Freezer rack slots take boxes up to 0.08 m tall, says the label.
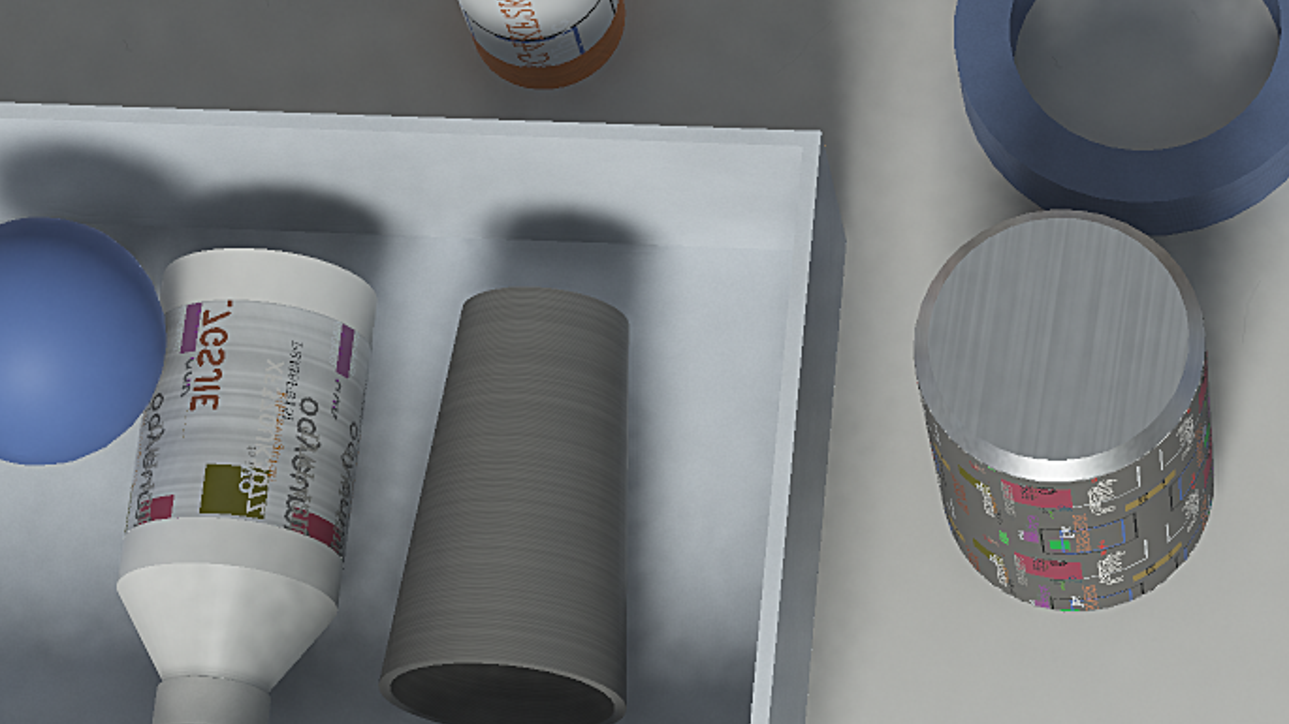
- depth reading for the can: 1.21 m
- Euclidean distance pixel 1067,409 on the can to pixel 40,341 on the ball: 0.27 m
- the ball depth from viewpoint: 1.25 m
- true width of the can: 0.07 m
